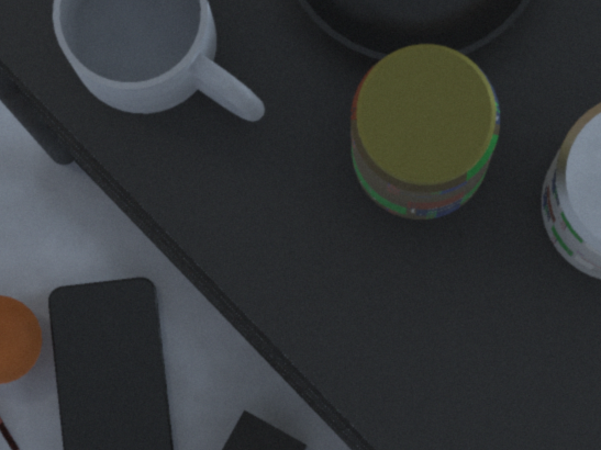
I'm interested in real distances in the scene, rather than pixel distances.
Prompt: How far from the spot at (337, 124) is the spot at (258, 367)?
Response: 0.7 metres.

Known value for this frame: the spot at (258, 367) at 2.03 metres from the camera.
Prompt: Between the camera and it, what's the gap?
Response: 2.03 metres.

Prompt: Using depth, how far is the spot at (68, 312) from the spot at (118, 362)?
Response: 0.05 metres.

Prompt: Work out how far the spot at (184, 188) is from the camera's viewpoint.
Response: 1.35 metres.

